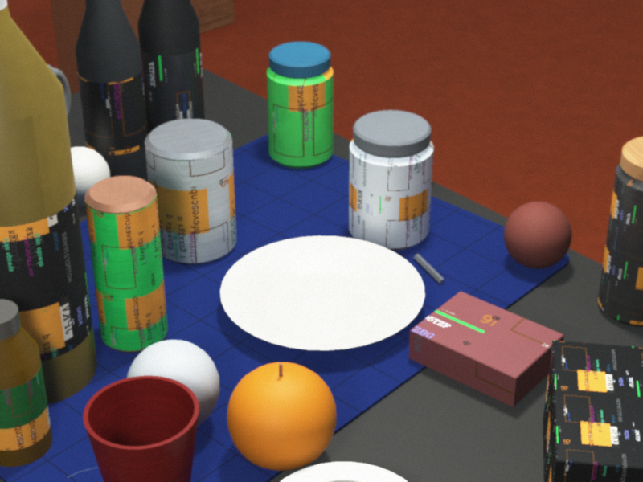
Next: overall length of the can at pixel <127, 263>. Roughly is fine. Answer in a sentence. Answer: It's 14 cm long.
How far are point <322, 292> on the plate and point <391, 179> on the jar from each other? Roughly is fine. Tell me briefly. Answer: About 11 cm, straight-line.
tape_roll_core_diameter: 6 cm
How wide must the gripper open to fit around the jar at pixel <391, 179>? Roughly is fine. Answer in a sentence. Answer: I'd estimate 7 cm.
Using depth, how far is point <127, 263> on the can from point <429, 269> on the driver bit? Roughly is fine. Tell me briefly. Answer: About 28 cm.
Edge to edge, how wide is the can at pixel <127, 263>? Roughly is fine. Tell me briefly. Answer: Just about 5 cm.
